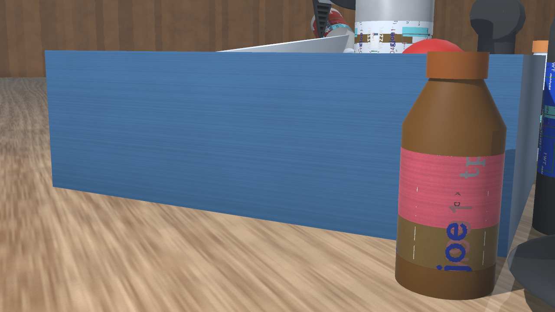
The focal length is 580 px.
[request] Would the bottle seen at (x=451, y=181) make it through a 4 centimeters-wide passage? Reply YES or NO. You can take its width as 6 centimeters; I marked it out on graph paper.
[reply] NO.
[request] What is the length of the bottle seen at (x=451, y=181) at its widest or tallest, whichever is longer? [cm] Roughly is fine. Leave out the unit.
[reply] 15
